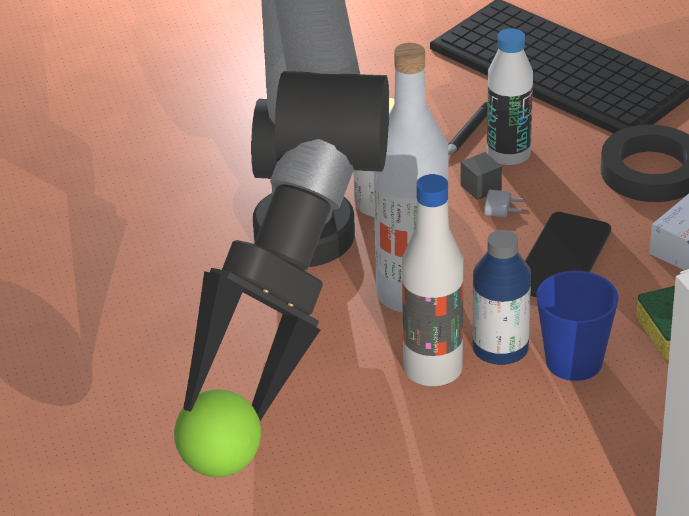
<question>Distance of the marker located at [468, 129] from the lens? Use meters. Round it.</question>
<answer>Somewhere near 2.6 m.</answer>
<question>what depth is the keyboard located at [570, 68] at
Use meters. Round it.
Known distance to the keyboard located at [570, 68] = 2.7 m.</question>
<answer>The answer is 2.7 m.</answer>
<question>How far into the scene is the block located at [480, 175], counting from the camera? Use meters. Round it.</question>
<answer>It's 2.5 m away.</answer>
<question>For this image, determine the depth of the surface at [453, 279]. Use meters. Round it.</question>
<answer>It's 2.2 m away.</answer>
